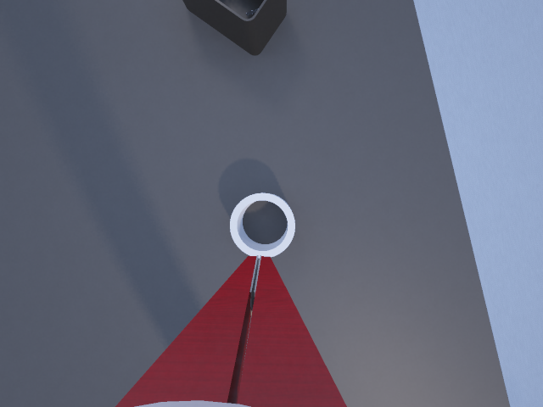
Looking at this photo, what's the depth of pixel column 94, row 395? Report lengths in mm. Approximately 436 millimeters.
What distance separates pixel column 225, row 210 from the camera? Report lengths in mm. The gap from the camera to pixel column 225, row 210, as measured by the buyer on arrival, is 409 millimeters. 409 millimeters, as you mentioned.
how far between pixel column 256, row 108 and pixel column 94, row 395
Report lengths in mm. I get 586 millimeters.
